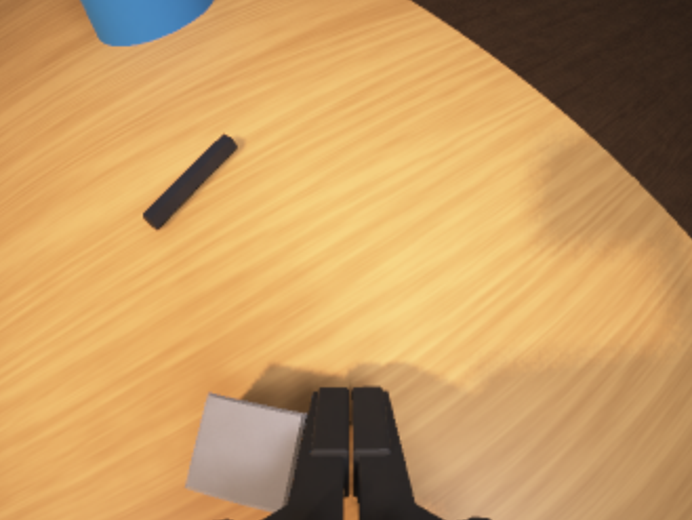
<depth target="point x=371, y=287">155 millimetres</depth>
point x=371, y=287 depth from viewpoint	155 millimetres
